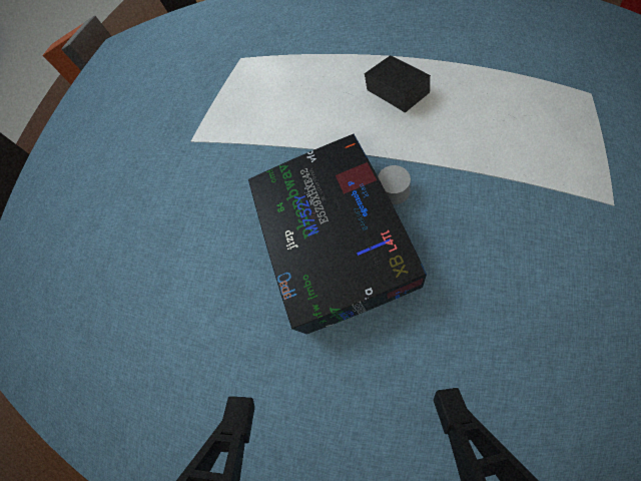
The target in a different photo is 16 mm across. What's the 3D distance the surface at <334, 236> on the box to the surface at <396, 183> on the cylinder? 97 mm
